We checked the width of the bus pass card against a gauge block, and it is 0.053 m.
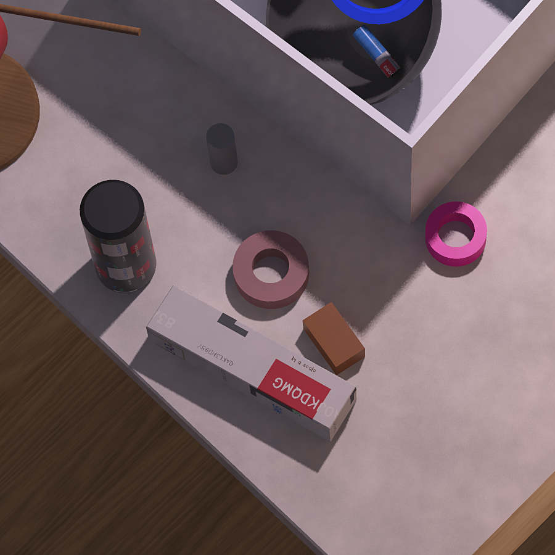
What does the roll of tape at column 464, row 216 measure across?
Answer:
I'd estimate 0.05 m.
